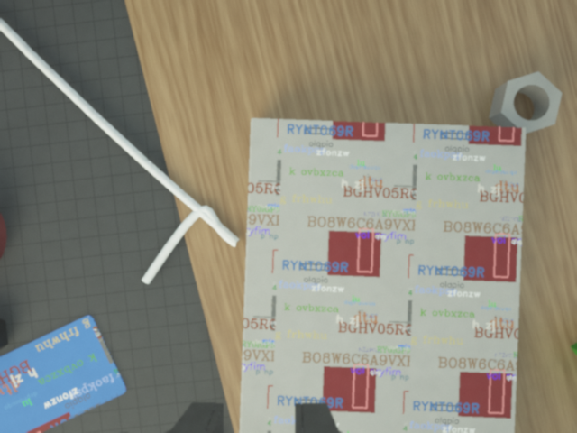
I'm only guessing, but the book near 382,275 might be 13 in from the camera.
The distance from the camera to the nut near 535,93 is 10.8 in.
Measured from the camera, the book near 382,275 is 10.1 in away.
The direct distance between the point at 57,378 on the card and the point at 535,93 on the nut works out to 13.5 in.
